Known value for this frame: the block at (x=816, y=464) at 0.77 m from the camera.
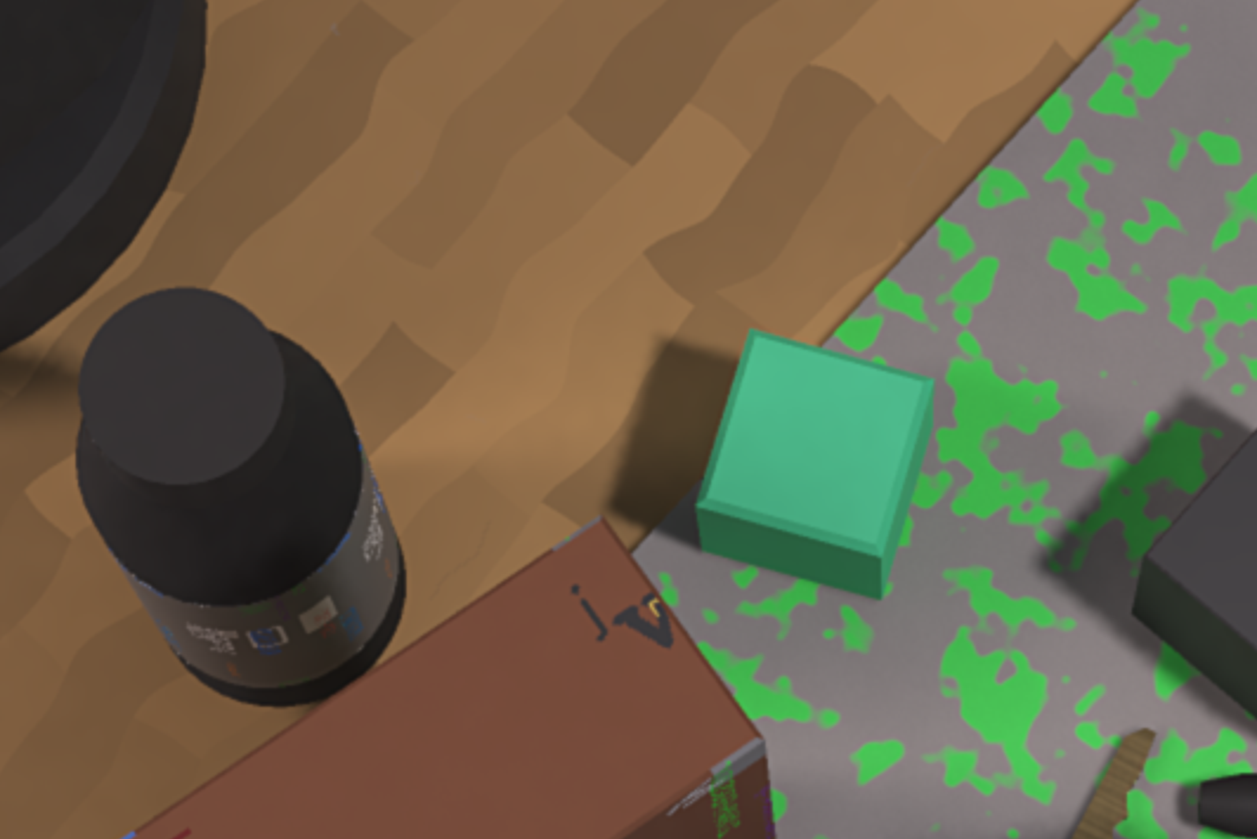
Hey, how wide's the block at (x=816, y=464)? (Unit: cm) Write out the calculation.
Depth ≈ 77.0 cm (your figure)
Opposite edges: (718, 436), (913, 492)
Size in the image = √((913 − 718)² + (492 − 436)²) = 203 px
Focal length ≈ 4710 px
True size = depth × size in the image ÷ focal length = 77.0 × 203 ÷ 4710 = 3.3 cm
